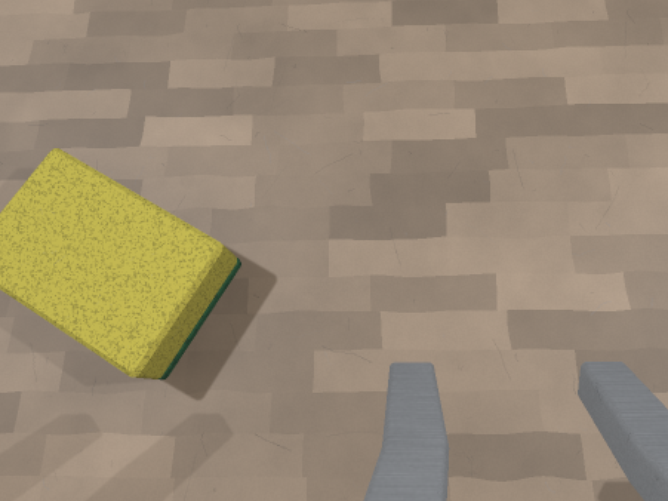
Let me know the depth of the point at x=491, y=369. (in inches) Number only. 9.4
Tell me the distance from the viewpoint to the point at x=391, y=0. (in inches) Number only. 11.6
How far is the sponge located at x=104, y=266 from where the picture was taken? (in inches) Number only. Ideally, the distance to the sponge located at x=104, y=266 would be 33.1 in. 9.3
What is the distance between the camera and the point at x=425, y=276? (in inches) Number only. 9.9
